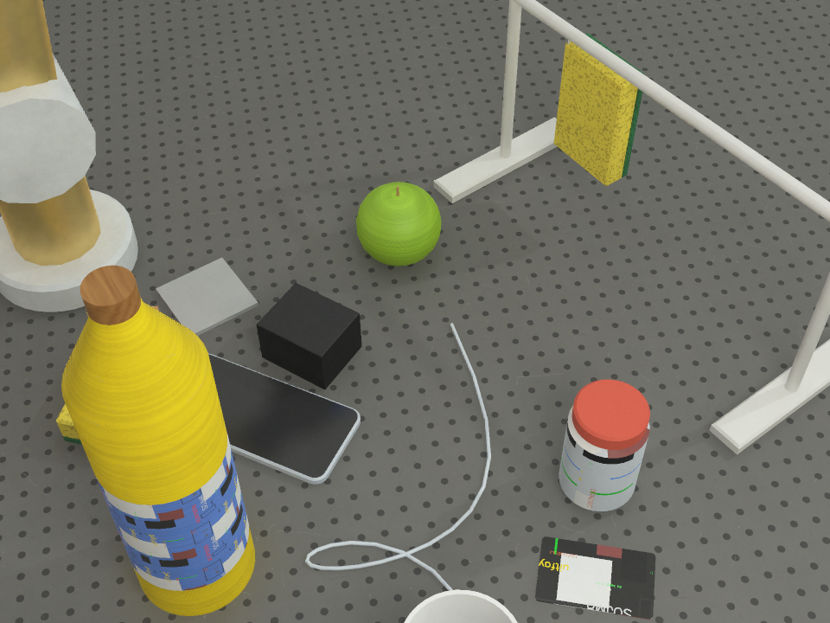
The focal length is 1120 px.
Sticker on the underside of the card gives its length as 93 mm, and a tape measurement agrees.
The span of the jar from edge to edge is 63 mm.
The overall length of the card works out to 93 mm.
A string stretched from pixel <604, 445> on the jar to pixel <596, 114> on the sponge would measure 345 mm.
